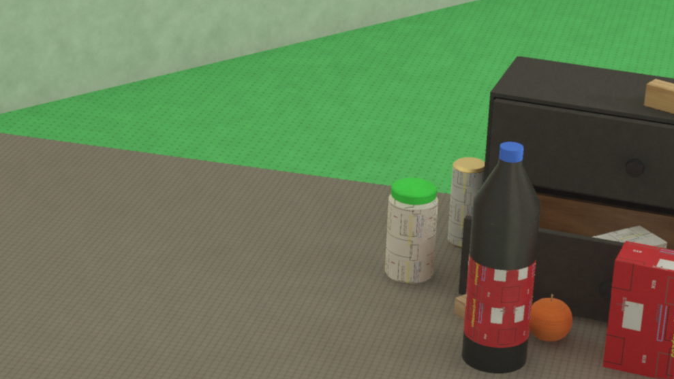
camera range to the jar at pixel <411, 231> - 2.38 metres
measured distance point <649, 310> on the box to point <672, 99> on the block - 0.35 metres
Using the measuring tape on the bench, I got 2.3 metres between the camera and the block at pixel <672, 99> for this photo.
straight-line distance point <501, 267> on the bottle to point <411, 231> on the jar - 0.27 metres
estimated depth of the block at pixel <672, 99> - 2.3 metres
